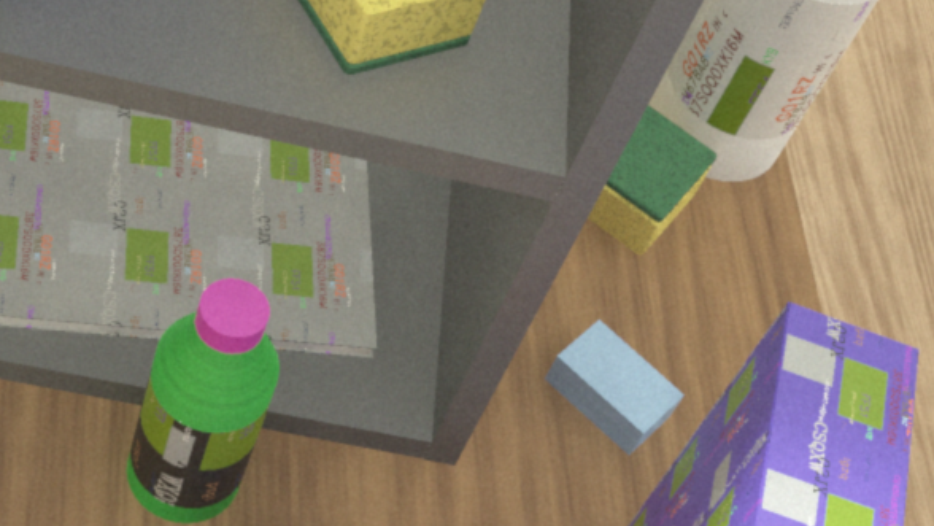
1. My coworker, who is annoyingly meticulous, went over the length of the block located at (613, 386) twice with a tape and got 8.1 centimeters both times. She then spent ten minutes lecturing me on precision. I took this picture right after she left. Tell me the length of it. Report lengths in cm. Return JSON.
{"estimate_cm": 8.1}
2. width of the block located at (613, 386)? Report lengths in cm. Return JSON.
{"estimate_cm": 5.5}
